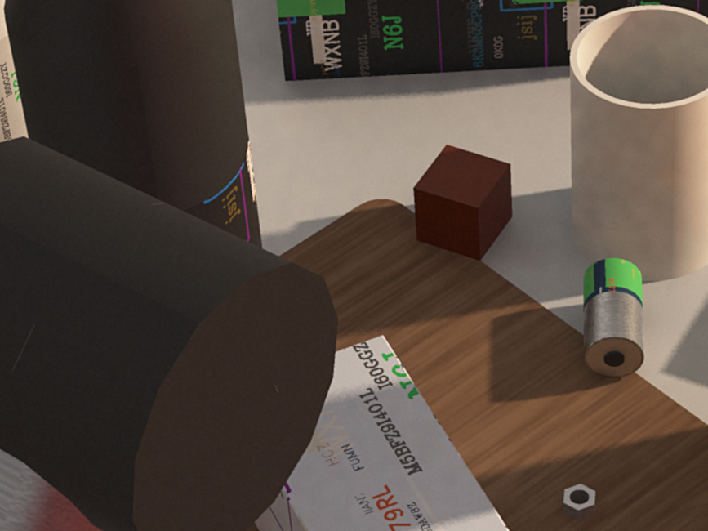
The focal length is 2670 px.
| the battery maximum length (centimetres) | 6 |
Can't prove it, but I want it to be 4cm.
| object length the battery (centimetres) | 6 |
